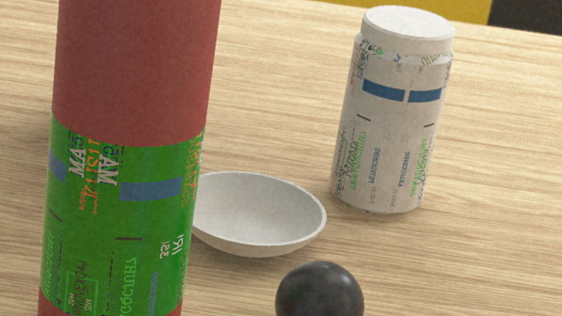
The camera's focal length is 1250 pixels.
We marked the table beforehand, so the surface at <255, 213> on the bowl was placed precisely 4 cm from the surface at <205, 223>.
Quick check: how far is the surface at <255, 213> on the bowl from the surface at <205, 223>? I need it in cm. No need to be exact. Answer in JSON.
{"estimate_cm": 4}

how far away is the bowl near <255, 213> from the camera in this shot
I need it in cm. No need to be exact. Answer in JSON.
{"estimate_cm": 85}

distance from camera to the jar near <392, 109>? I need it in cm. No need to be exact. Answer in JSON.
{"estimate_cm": 84}

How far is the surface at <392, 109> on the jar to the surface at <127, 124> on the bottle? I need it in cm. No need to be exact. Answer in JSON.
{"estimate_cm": 29}

